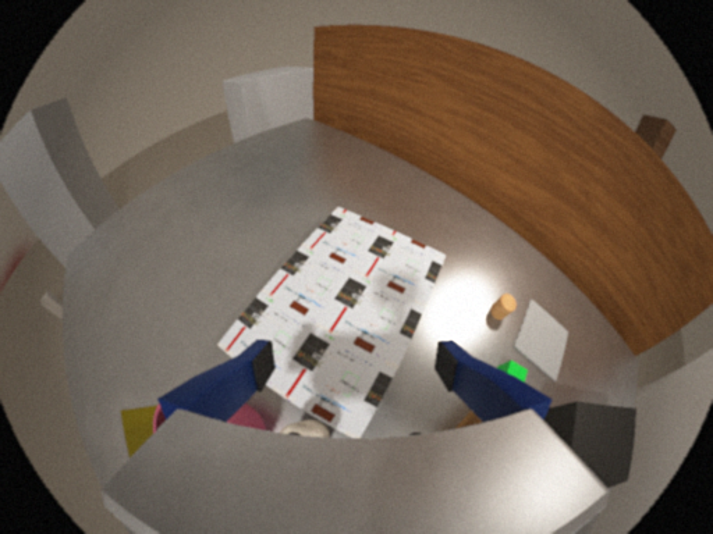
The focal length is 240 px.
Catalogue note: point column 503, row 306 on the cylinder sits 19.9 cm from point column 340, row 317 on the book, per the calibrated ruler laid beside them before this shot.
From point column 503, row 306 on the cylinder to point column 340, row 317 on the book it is 19.9 cm.
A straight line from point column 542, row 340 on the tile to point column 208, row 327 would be 43.8 cm long.
